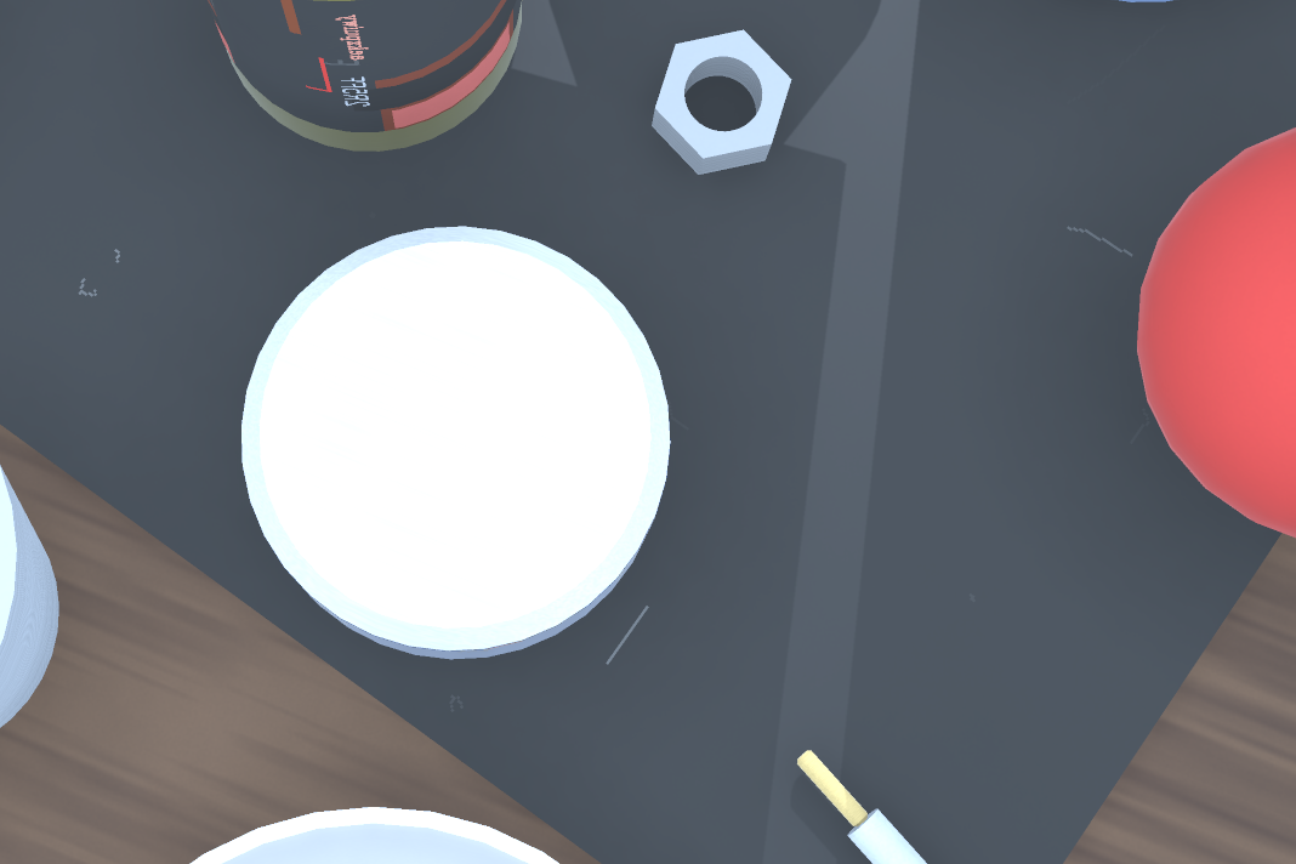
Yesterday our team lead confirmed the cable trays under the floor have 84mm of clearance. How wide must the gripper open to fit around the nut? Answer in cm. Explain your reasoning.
Depth ≈ 50.4 cm
Endpoints: (662, 84), (778, 120)
Size in the image = sqrt((778 - 662)^2 + (120 - 84)^2) = 121 px
Focal length ≈ 2390 px
Actual size = depth * size in the image / focal length = 50.4 * 121 / 2390 = 2.6 cm
